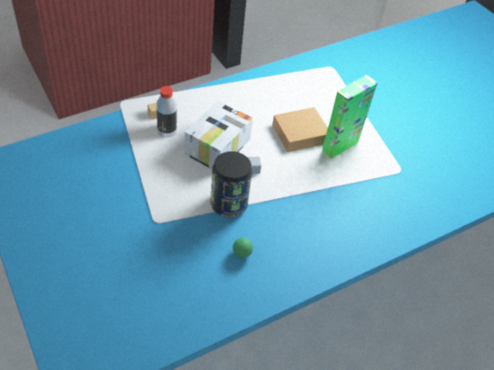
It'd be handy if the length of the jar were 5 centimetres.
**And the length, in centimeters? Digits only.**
15

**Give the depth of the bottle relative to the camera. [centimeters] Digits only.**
144

